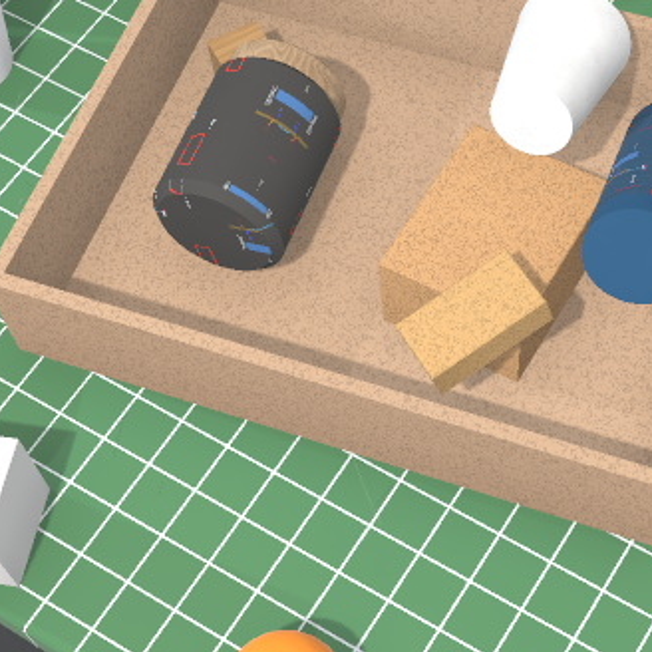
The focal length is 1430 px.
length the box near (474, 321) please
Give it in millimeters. The longest visible dimension of the box near (474, 321) is 74mm.
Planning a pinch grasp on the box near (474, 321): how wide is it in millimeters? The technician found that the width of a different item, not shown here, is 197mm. The box near (474, 321) has a width of 46mm.
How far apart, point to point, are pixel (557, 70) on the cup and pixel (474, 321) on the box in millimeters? A string stretched from pixel (557, 70) on the cup to pixel (474, 321) on the box would measure 157mm.
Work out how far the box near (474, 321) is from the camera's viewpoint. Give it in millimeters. Measured from the camera, the box near (474, 321) is 769mm away.
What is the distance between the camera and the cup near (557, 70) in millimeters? Along the camera's viewing axis, the cup near (557, 70) is 804mm out.
